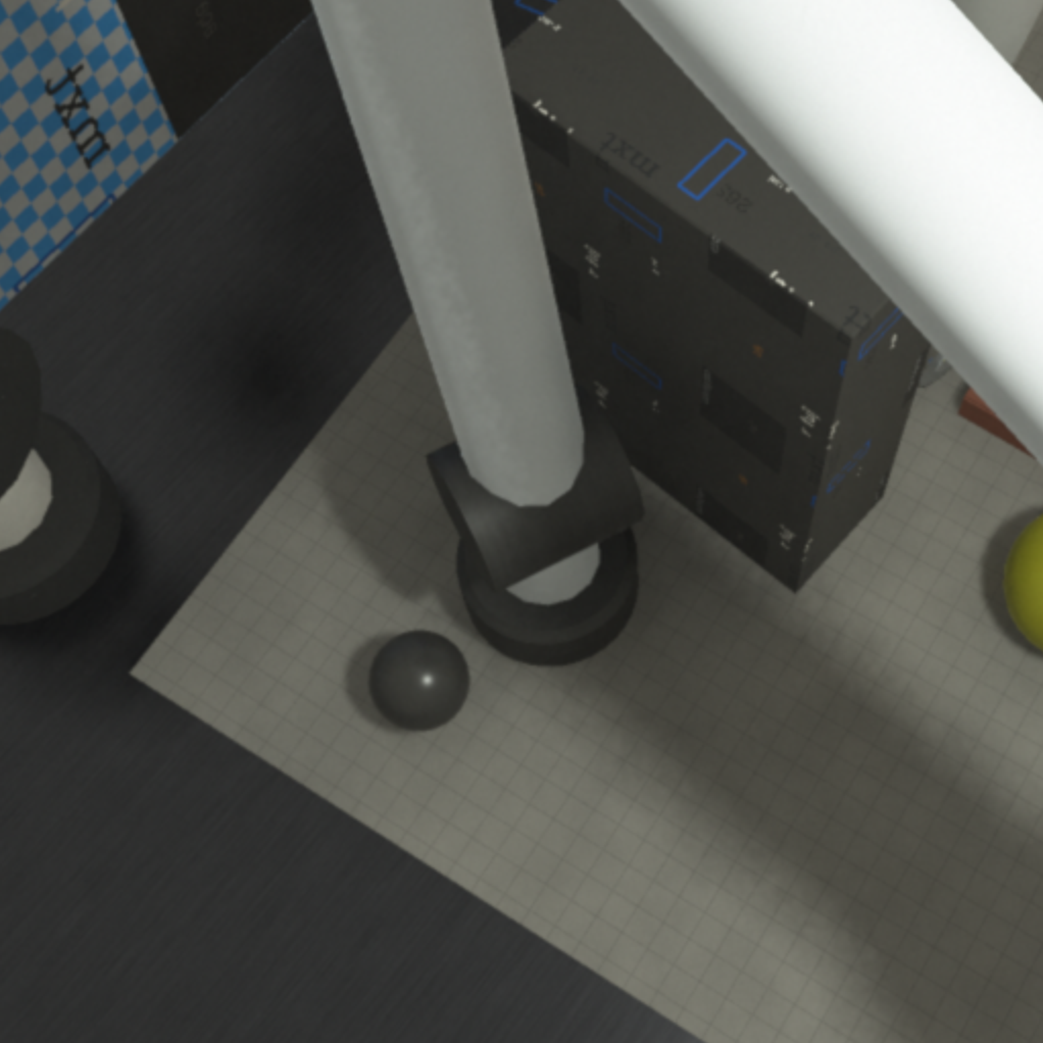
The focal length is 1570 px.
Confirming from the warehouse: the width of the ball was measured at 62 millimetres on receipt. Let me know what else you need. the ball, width 62 millimetres
